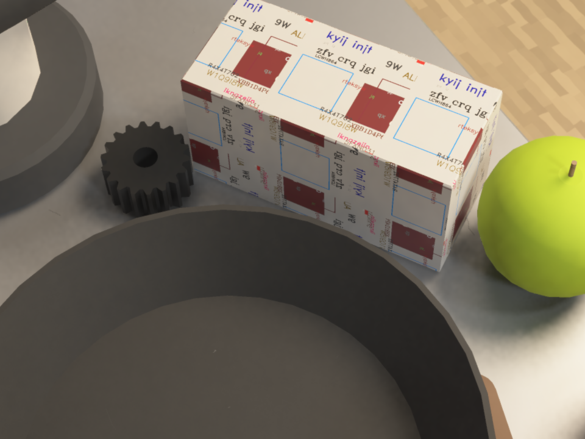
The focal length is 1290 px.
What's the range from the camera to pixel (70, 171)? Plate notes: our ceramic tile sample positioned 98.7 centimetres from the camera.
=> The range from the camera to pixel (70, 171) is 67.6 centimetres.
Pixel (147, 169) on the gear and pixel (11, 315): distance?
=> As the crow flies, pixel (147, 169) on the gear to pixel (11, 315) is 10.9 centimetres.
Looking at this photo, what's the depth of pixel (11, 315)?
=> Measured from the camera, pixel (11, 315) is 59 centimetres away.
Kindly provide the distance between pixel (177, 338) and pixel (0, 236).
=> Going straight from pixel (177, 338) to pixel (0, 236) covers 11.3 centimetres.
